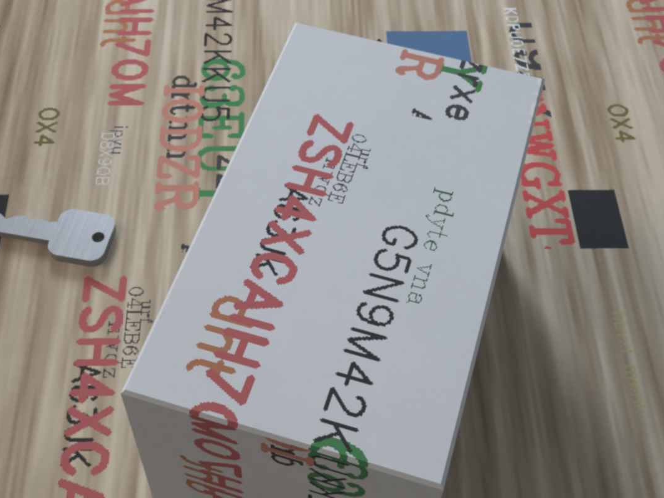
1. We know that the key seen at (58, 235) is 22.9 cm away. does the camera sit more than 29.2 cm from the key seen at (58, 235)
No
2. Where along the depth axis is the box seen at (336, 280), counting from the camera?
16.3 cm.
